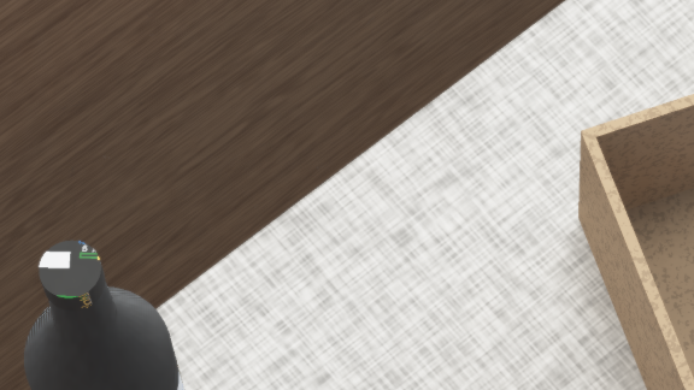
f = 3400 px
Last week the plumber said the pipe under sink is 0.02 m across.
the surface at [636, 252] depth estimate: 1.83 m
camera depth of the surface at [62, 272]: 1.64 m
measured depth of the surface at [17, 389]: 2.47 m
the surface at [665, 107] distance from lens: 1.86 m
